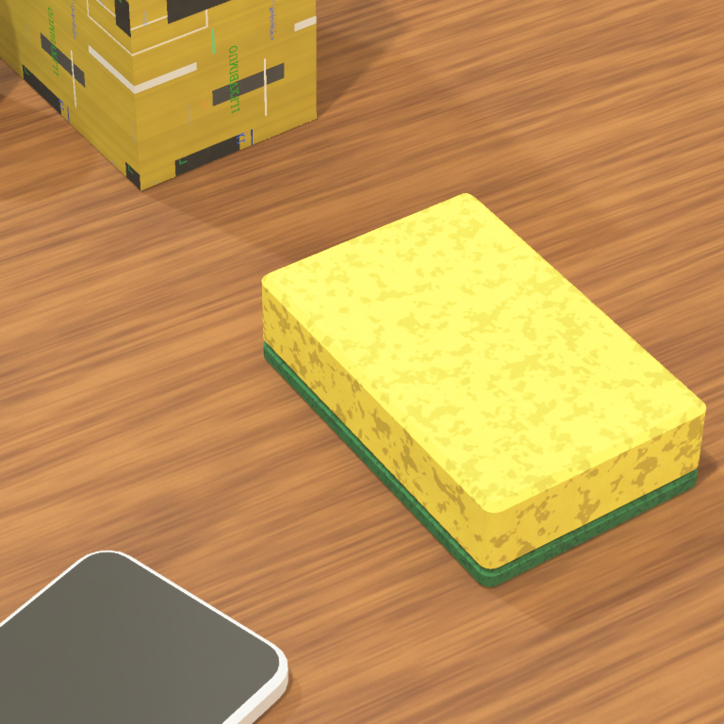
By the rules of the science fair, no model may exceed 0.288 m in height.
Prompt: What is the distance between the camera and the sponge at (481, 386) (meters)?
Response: 0.685

